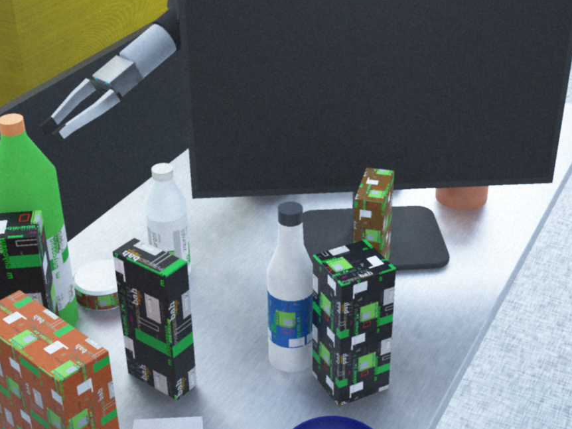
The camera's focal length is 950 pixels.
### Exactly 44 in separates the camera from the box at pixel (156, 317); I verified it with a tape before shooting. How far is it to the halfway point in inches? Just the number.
22

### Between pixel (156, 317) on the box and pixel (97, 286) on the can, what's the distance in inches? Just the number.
9

